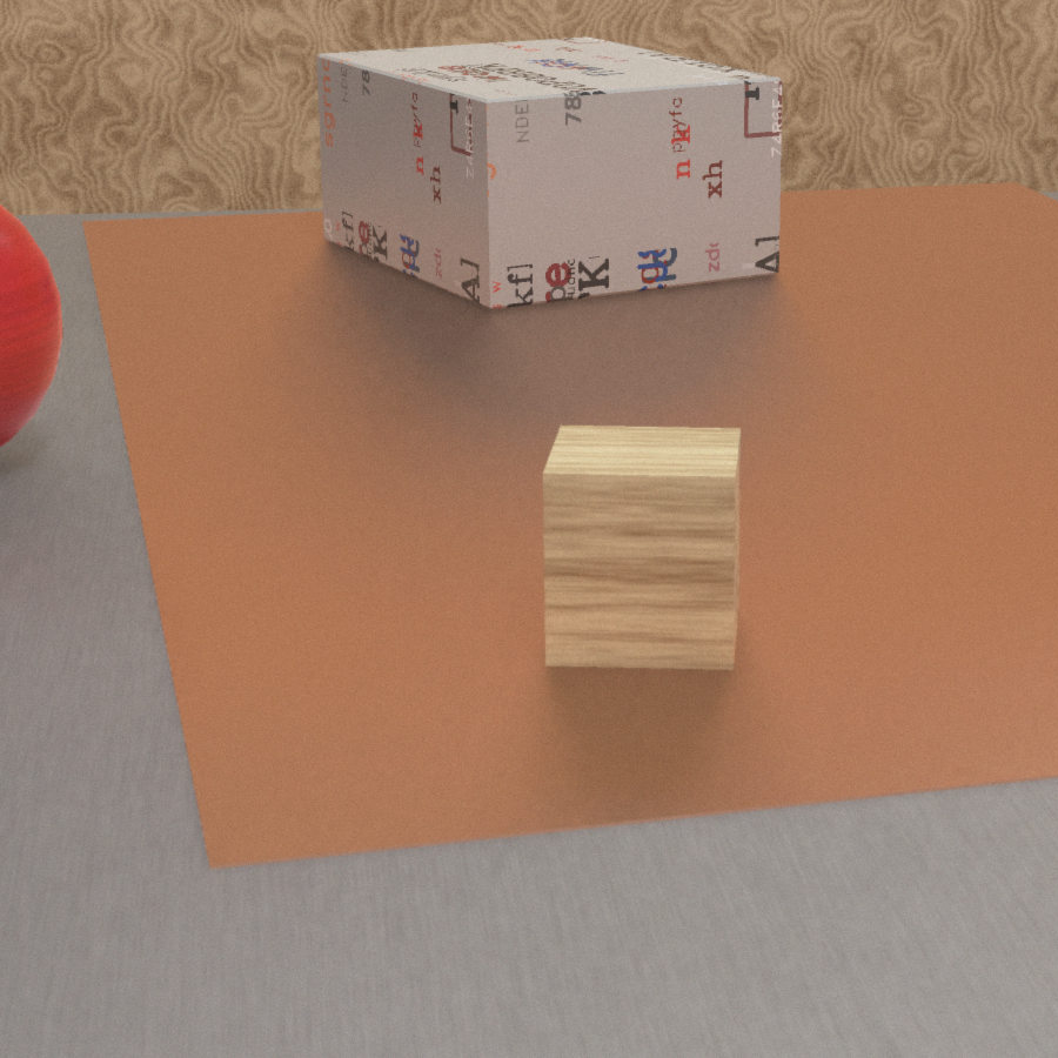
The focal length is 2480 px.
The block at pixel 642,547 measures 31 mm across.
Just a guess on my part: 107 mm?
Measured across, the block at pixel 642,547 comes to 31 mm.
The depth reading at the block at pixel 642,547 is 401 mm.
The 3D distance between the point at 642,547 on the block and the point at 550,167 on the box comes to 275 mm.
